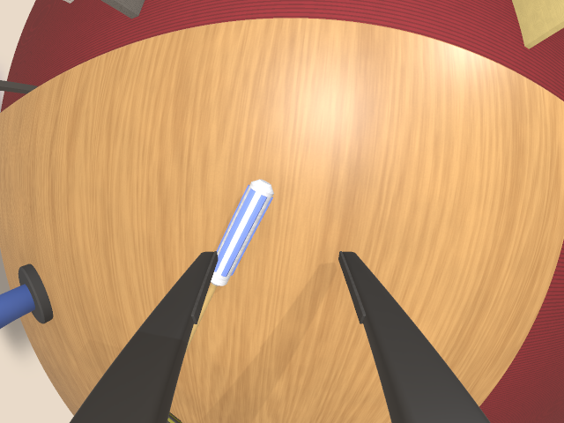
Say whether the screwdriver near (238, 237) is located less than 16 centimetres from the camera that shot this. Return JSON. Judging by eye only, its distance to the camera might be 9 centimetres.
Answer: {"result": true}
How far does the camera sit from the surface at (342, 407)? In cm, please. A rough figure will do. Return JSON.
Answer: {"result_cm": 13}
